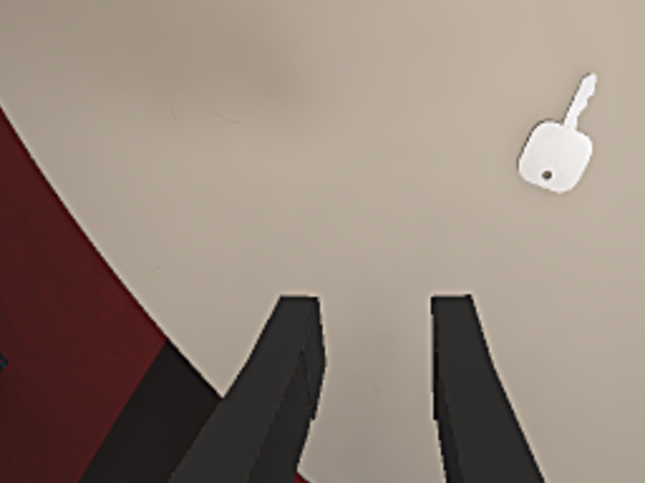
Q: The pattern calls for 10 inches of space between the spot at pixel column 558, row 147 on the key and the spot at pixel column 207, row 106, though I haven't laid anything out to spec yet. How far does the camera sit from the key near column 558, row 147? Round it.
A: 8 inches
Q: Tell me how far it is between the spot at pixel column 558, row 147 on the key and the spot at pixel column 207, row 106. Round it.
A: 5 inches
